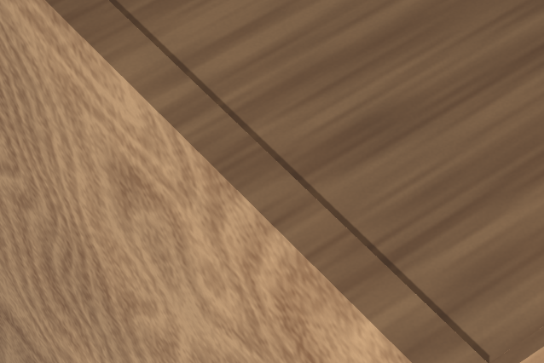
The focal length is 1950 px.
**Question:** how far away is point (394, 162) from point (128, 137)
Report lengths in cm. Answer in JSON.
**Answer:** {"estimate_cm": 7.7}

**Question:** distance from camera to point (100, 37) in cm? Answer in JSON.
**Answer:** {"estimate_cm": 48.1}

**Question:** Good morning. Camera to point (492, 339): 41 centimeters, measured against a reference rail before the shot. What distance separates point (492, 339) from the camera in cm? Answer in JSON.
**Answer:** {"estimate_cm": 41}

